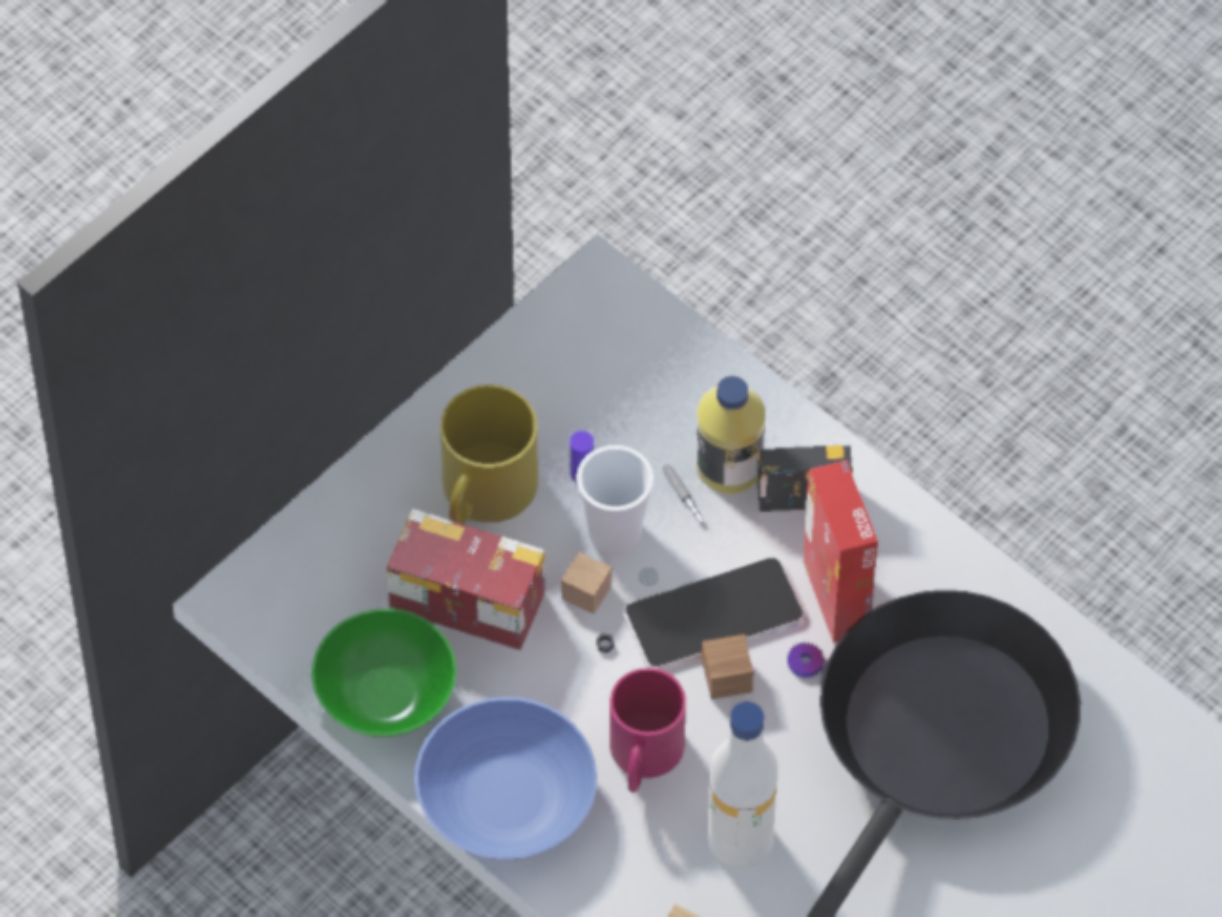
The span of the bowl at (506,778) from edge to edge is 0.16 metres.
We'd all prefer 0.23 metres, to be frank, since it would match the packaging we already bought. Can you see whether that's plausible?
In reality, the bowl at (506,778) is 0.16 metres wide.
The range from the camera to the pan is 4.71 metres.
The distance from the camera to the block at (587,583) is 4.75 metres.
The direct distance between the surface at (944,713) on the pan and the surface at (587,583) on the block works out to 0.35 metres.
